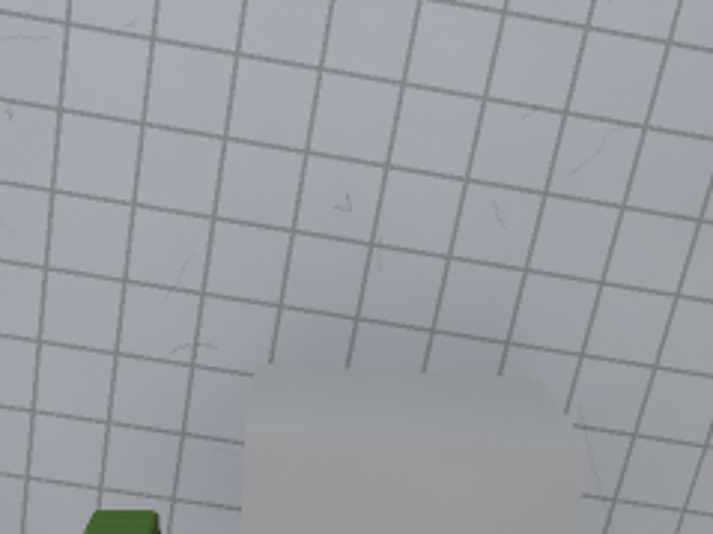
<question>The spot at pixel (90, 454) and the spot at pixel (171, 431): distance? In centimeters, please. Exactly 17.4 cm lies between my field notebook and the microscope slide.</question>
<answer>1.8 cm</answer>
